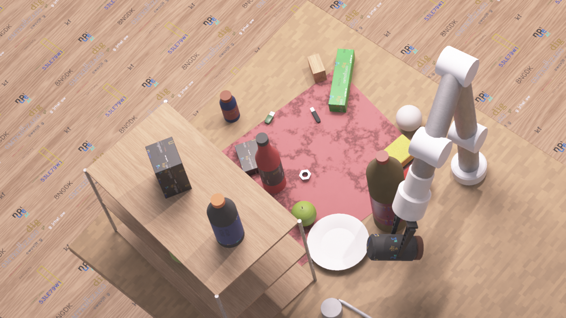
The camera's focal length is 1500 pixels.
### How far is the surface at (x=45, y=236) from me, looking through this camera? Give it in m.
about 4.53 meters

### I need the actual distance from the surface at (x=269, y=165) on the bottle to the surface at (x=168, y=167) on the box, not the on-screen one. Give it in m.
about 0.39 meters

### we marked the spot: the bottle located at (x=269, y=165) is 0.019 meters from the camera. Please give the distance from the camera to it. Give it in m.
That 0.019 meters doesn't fit this picture. I'd estimate 3.64 meters.

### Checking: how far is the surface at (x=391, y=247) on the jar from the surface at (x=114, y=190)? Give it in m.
about 0.65 meters

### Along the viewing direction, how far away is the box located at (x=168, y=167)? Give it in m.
about 3.32 meters

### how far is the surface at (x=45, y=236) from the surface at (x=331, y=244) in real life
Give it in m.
about 1.2 meters

